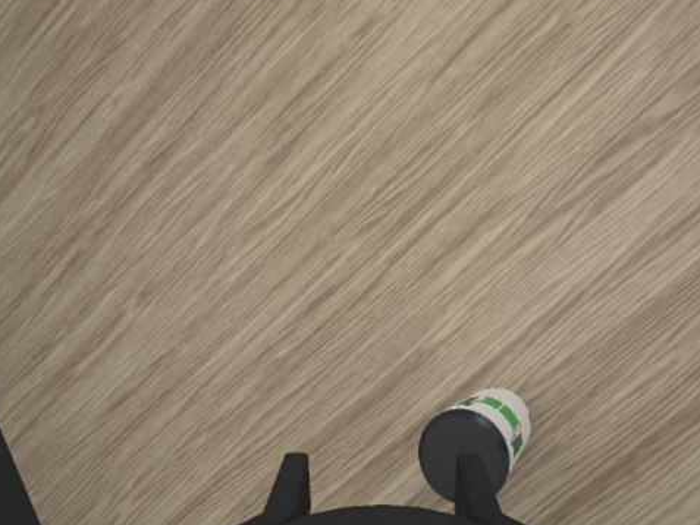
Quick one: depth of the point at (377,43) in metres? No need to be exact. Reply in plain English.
Somewhere near 0.5 m.
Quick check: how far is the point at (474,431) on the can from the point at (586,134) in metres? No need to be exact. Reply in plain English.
They're about 0.26 m apart.
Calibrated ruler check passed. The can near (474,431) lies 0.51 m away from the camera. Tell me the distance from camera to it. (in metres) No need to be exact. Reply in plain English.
It's 0.51 m away.
